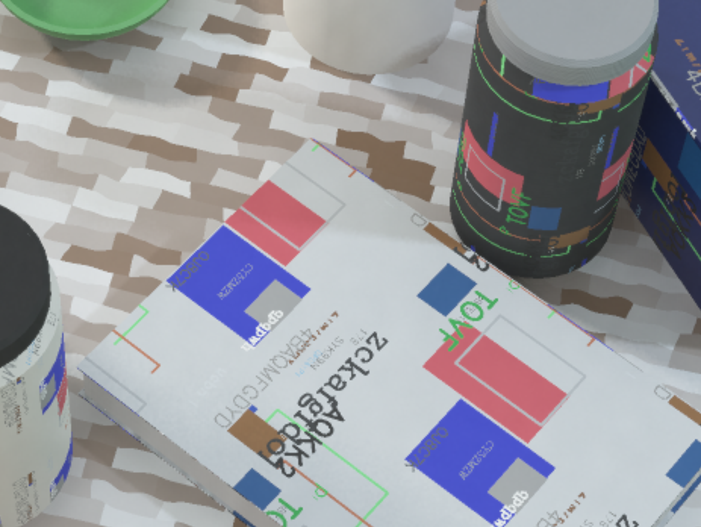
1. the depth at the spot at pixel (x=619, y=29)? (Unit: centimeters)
90.9 cm.
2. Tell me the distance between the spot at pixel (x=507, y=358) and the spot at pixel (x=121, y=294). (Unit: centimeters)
15.5 cm.
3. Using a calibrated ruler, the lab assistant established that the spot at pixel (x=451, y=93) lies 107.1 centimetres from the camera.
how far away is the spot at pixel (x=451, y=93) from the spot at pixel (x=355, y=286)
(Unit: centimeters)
11.9 cm.
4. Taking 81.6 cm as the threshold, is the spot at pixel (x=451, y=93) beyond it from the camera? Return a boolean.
True
